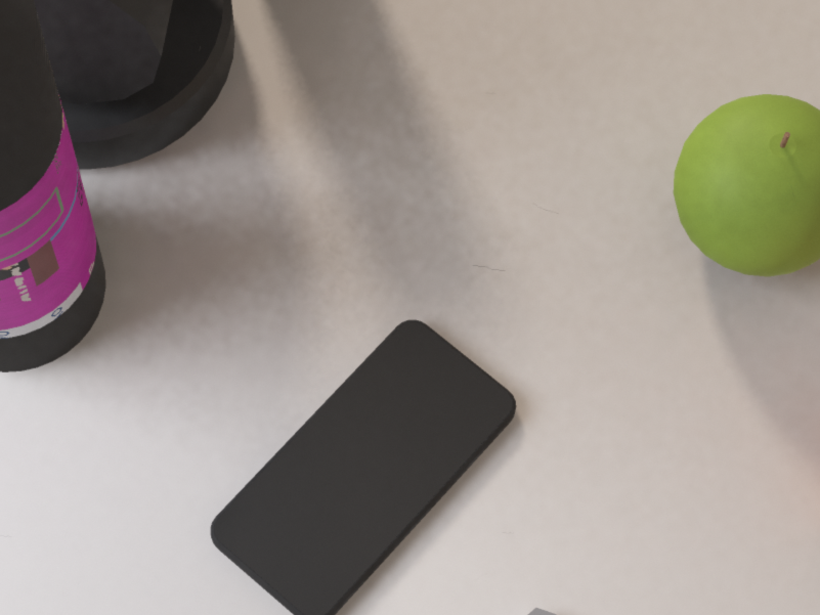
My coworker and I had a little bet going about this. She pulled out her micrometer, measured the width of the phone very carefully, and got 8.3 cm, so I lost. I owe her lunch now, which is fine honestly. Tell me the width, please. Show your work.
Real size ≈ 8.3 cm (as stated)
No estimate is needed, so the answer is 8.3 cm.
